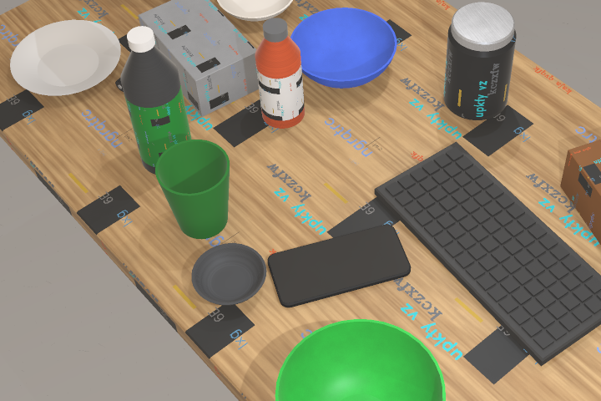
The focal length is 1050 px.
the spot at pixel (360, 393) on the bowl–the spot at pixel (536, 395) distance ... 0.187 m
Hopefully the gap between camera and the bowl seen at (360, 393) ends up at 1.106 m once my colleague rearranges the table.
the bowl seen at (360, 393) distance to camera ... 1.116 m
